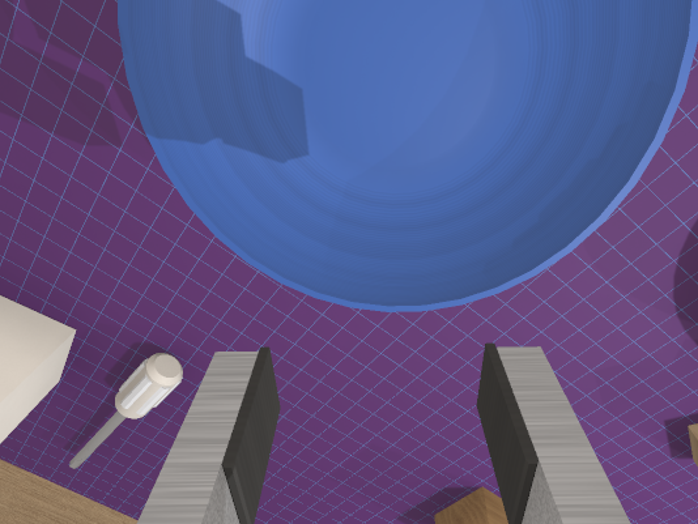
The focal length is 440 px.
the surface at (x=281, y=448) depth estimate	29 centimeters.
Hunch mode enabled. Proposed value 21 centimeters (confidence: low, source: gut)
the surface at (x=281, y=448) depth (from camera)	29 centimeters.
